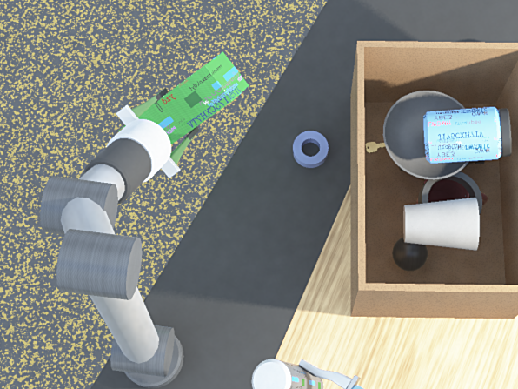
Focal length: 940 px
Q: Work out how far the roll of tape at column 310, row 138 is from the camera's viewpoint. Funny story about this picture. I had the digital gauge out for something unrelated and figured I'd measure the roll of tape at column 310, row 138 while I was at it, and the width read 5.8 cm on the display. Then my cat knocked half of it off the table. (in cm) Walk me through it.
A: Actual size ≈ 5.8 cm, as given
Opposite edges: (293, 149), (328, 149)
Size in pixels = 328 - 293 = 35 px
Depth = focal length × actual size / size in pixels = 940 × 5.8 / 35 = 155.8 cm
